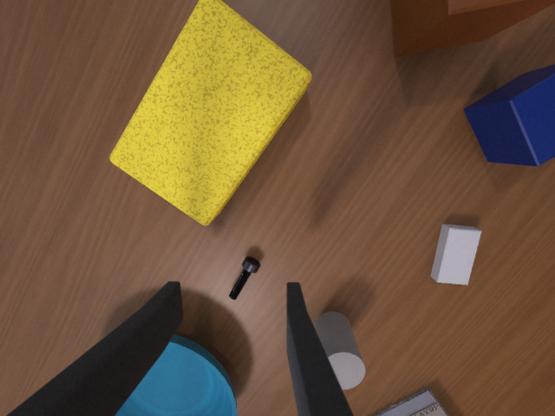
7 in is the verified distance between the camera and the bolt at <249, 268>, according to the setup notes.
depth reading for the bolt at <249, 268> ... 7 in.
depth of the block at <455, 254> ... 6.8 in.
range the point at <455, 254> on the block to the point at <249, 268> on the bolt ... 5.1 in.
